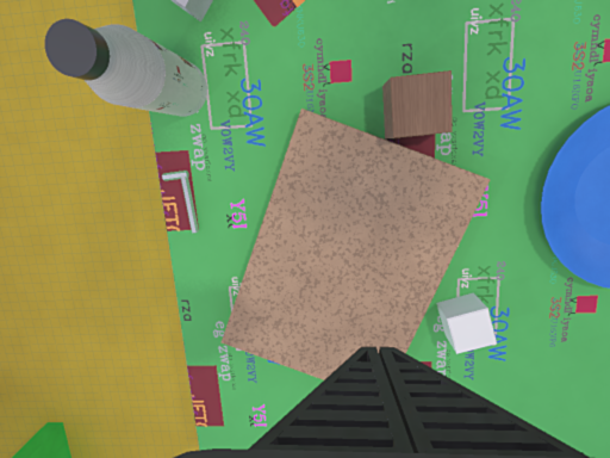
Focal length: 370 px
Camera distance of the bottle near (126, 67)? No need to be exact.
0.23 m.
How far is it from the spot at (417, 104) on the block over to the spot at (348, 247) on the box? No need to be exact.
0.14 m.
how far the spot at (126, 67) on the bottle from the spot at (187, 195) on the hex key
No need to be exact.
0.16 m.
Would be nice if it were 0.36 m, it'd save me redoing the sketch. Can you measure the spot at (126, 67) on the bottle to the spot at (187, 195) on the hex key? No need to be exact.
0.16 m.
